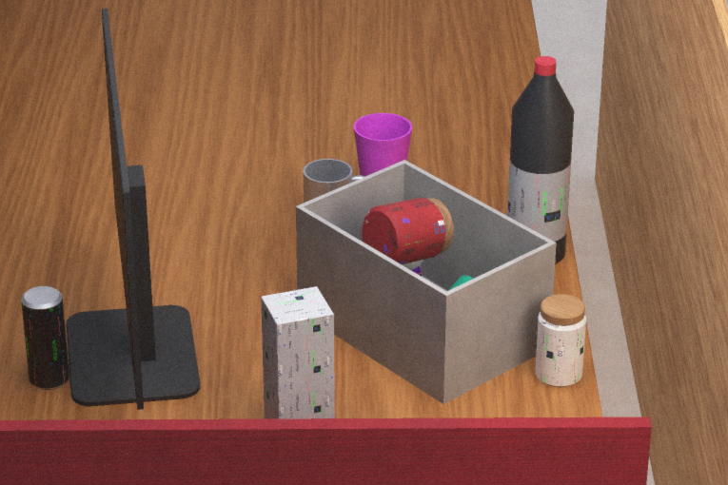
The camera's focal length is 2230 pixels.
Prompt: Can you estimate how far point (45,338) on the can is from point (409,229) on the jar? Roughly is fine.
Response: 0.5 metres

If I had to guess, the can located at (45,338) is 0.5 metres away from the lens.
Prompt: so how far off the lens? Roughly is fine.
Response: 2.9 metres

